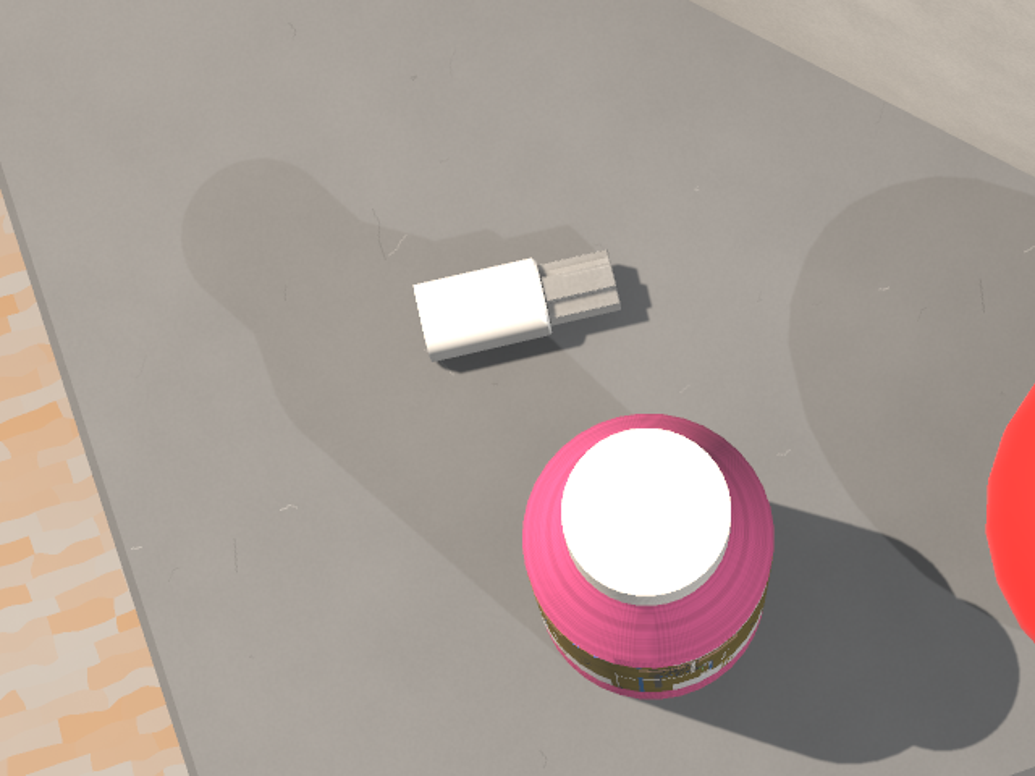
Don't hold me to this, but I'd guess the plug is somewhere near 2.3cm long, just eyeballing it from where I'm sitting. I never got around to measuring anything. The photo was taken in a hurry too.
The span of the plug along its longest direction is 4cm.
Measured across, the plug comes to 1.6cm.
